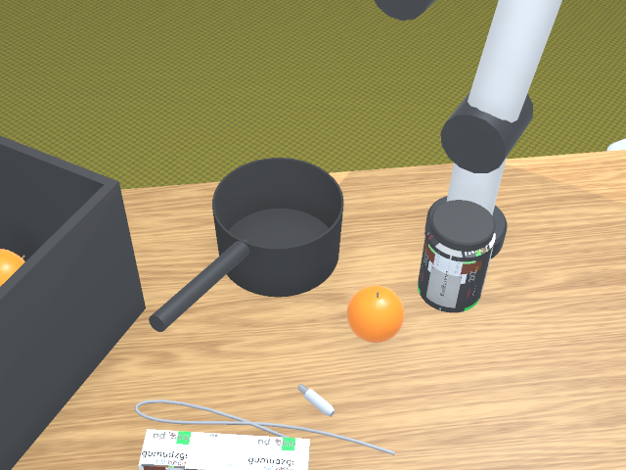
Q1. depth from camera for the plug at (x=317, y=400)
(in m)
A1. About 0.945m.

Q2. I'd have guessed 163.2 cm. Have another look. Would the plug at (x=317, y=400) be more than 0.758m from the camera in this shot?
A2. yep

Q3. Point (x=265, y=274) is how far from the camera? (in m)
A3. Close to 1.035m.

